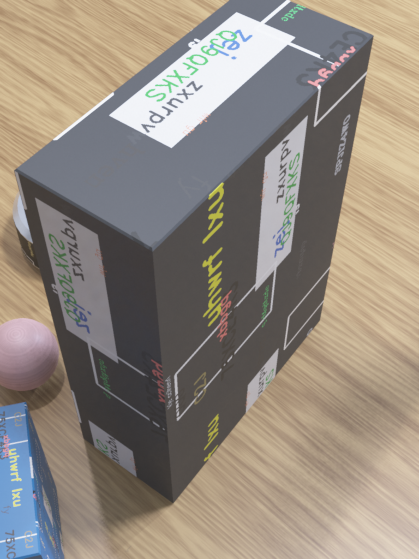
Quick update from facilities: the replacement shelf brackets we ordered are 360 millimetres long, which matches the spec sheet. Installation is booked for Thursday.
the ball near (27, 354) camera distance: 460 millimetres
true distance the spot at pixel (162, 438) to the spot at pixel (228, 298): 79 millimetres
